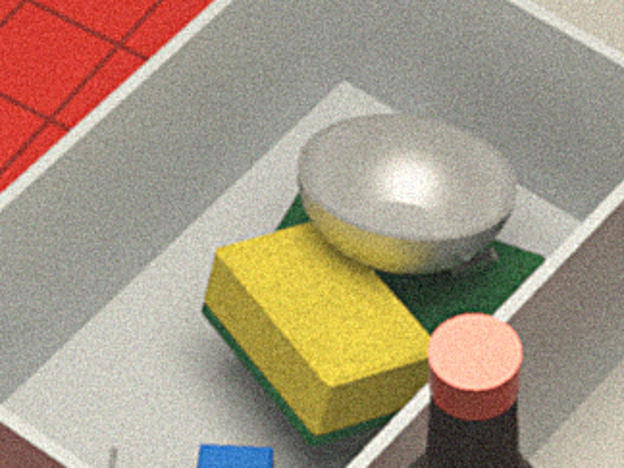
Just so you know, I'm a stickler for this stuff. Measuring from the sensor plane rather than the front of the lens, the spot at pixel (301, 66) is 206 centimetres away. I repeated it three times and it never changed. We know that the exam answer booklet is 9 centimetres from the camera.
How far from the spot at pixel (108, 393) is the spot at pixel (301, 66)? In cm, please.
Approx. 25 centimetres.
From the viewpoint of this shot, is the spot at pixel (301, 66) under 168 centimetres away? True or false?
False.
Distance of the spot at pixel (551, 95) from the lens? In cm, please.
Approx. 197 centimetres.
